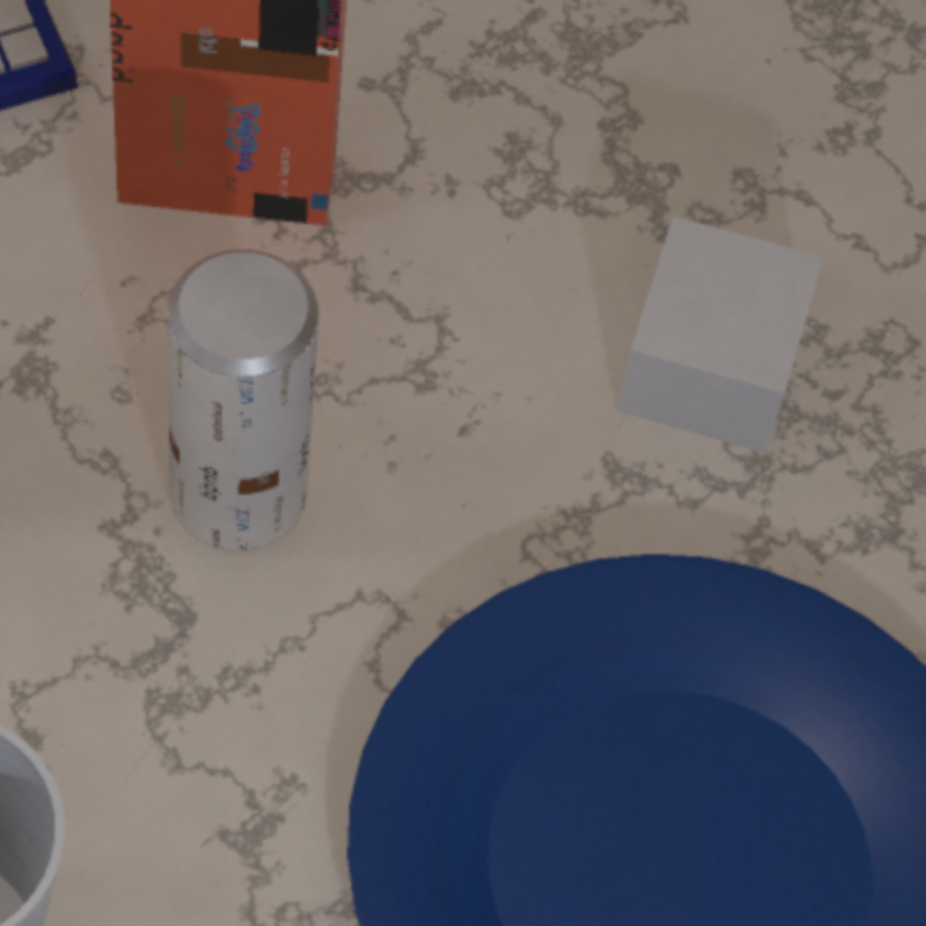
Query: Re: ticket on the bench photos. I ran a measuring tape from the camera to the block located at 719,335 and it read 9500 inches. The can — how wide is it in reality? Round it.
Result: 2 inches.
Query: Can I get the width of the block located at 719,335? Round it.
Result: 2 inches.
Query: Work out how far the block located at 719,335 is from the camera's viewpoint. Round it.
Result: Roughly 44 inches. The 9500 inches figure must have the wrong number or unit.
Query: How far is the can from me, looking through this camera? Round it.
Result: 40 inches.
